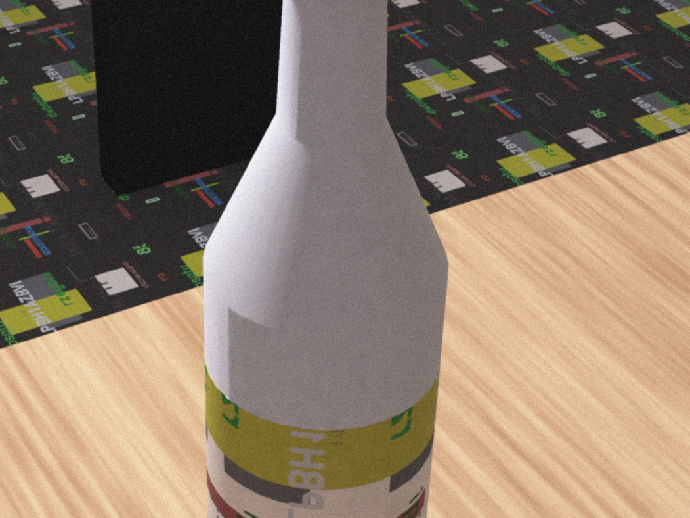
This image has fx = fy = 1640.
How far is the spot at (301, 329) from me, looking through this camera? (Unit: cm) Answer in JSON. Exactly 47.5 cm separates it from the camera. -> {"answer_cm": 47.5}
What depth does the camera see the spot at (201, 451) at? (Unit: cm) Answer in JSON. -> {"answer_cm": 70.7}
